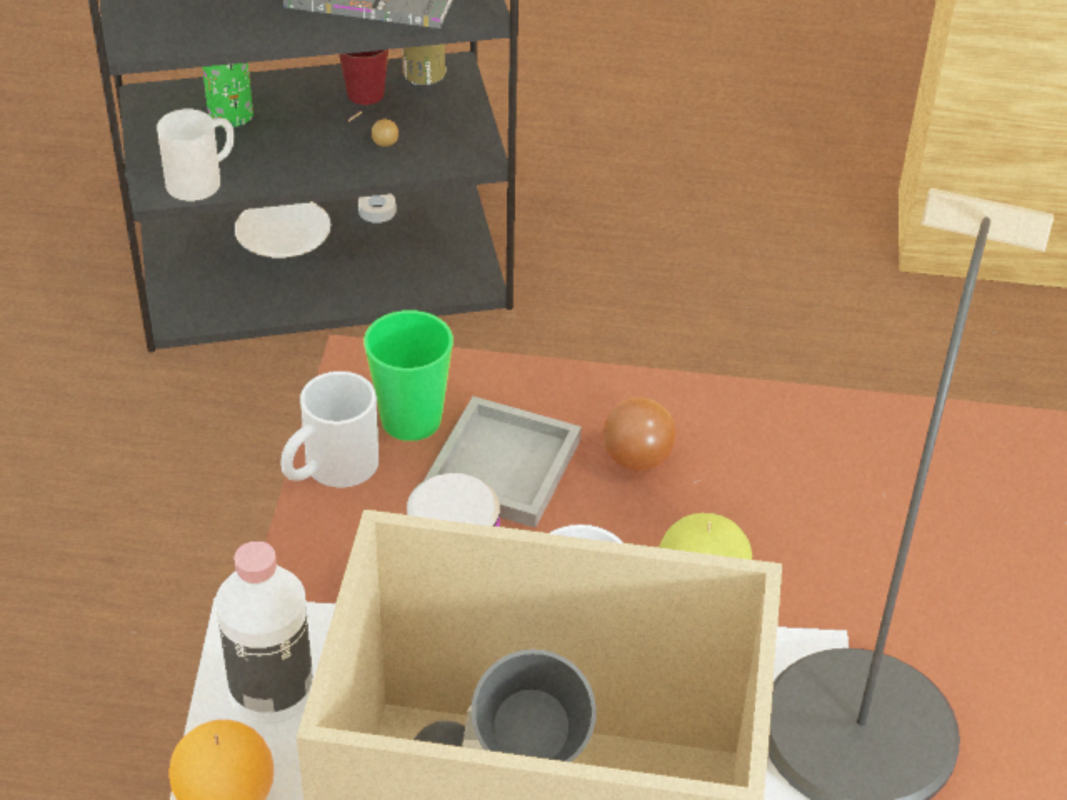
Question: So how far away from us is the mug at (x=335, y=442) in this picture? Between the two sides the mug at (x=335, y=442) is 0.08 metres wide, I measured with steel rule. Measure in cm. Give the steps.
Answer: Actual span ≈ 8.0 cm (given)
Edge pixels: (300, 429), (375, 429)
Span in pixels = 375 - 300 = 75 px
Focal length ≈ 1860 px
Distance = focal length × actual span / span in pixels = 1860 × 8.0 / 75 = 198.4 cm
